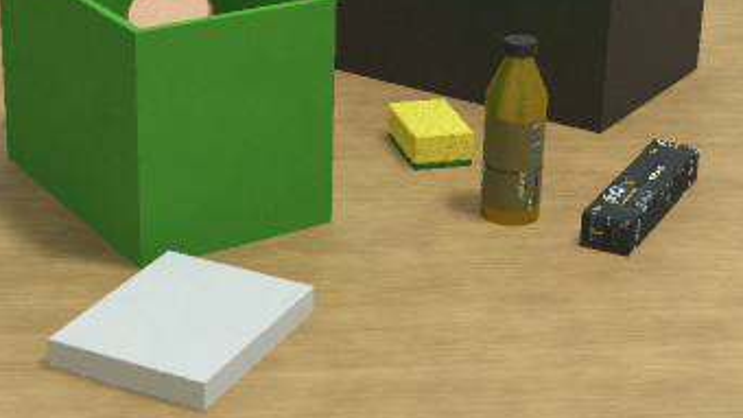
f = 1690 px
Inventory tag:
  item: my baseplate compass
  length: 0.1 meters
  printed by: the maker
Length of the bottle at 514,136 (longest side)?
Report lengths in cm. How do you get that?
Distance from the camera ≈ 155.3 cm
Edges: (509, 225), (520, 37)
Size in pixels = sqrt((520 - 509)^2 + (225 - 37)^2) = 188 px
Actual size = distance from the camera * size in pixels / focal length = 155.3 * 188 / 1690 = 17.3 cm
